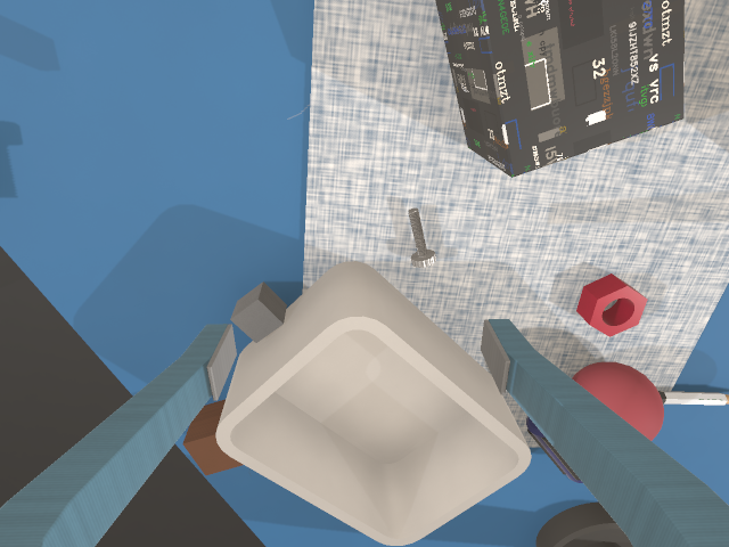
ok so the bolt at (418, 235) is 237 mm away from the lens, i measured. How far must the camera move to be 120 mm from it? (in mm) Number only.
117
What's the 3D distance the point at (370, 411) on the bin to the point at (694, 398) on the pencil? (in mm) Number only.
230
